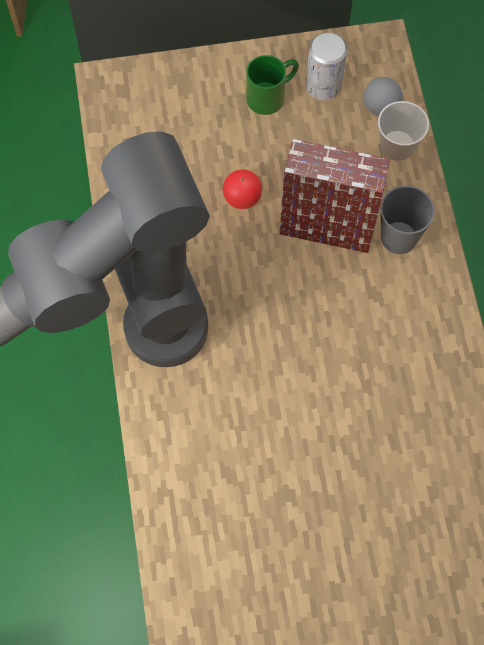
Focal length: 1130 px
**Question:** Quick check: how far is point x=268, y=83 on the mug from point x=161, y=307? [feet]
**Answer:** About 2 ft apart.

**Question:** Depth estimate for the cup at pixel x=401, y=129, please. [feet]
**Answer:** Maybe 6.7 ft.

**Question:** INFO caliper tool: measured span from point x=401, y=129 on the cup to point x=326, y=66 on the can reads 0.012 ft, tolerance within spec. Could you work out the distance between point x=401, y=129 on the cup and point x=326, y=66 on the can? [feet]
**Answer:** About 0.6 ft, going by the photo. Is 0.012 ft a typo?

